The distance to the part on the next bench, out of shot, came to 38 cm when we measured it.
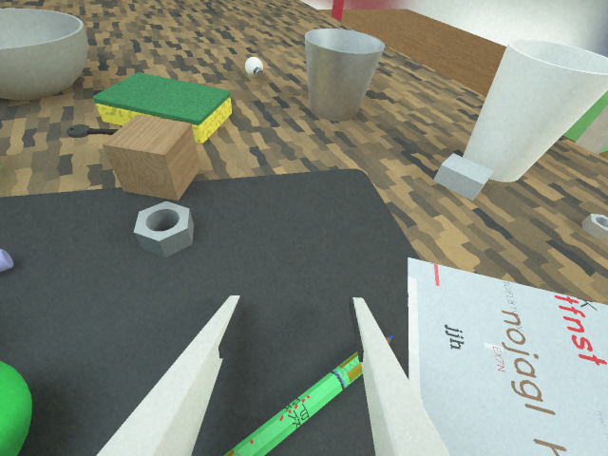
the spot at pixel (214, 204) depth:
23.2 cm.
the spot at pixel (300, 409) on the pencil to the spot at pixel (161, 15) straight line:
72.9 cm.
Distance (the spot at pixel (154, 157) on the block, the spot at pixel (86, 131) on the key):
13.6 cm.
